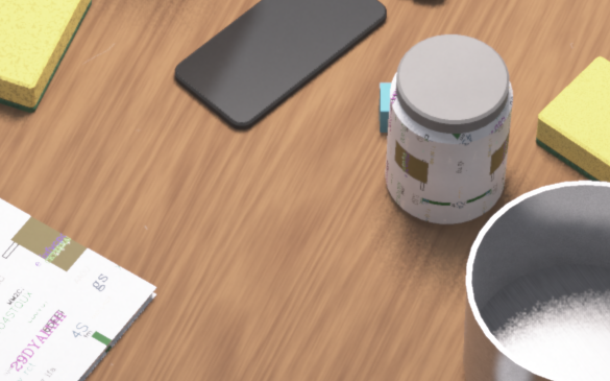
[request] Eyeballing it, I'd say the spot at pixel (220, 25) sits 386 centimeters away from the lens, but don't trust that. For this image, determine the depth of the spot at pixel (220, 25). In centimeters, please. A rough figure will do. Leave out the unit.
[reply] 325
